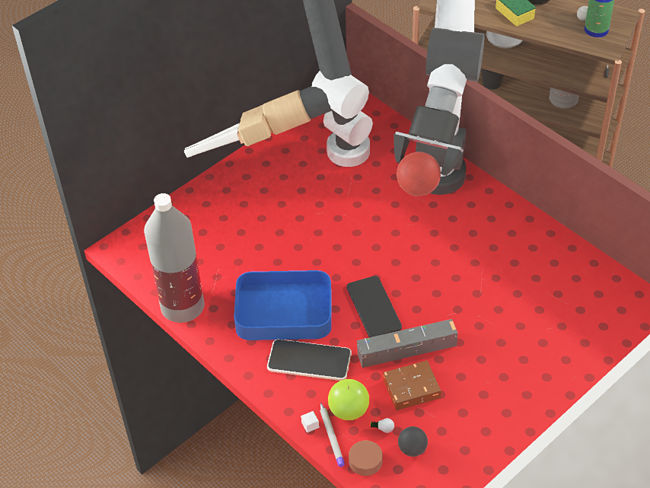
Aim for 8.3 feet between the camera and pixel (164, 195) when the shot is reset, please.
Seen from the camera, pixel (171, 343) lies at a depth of 9.9 feet.
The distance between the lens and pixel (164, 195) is 7.4 feet.
